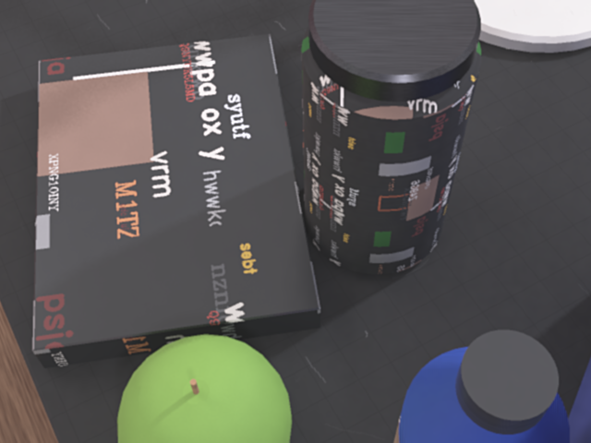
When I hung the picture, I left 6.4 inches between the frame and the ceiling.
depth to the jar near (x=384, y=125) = 13.3 inches
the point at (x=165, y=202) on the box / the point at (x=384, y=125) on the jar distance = 6 inches
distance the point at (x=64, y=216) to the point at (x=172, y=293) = 3 inches
